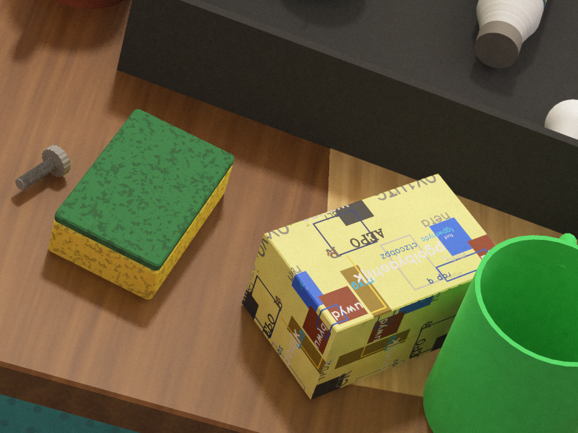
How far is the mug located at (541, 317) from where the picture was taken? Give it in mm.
approx. 1179 millimeters

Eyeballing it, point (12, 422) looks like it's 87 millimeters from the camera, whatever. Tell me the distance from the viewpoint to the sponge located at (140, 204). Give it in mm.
approx. 1183 millimeters

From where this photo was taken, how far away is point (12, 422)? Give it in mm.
approx. 1977 millimeters

